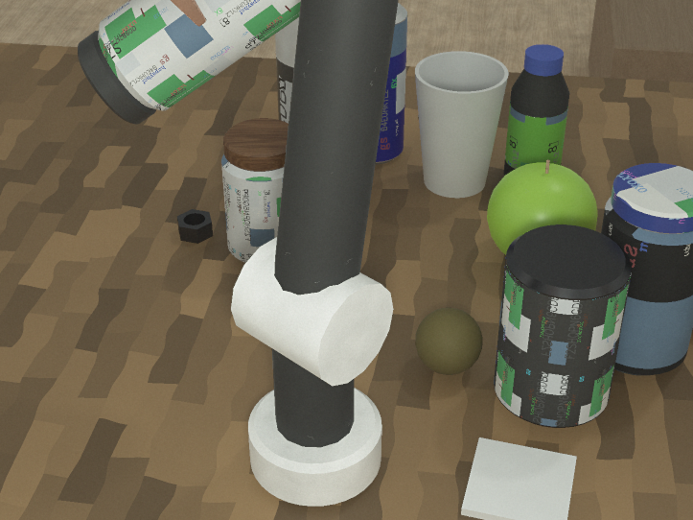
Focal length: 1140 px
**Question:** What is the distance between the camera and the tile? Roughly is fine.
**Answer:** 67 cm

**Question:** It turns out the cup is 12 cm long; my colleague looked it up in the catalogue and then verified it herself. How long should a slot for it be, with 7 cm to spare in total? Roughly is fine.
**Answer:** 19 cm

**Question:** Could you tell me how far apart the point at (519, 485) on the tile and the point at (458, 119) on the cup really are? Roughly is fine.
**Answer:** 32 cm

